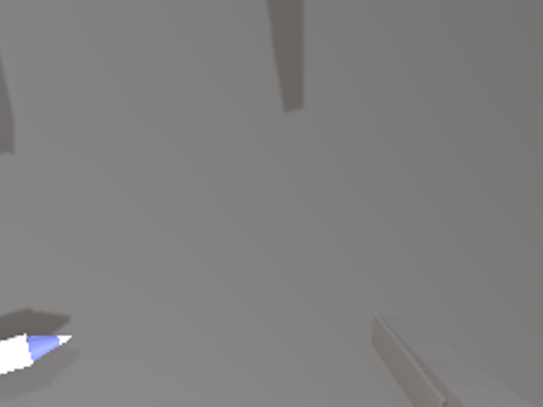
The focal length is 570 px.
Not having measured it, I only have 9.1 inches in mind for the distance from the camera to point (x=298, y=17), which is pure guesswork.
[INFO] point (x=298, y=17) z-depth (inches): 9.2
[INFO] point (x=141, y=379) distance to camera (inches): 7.6
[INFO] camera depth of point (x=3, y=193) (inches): 7.3
